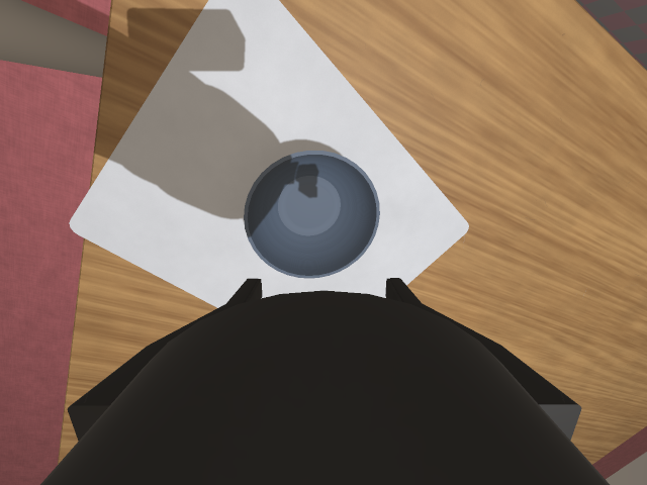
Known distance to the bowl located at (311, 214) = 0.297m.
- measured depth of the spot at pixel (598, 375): 0.56m
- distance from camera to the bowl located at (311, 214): 0.297m
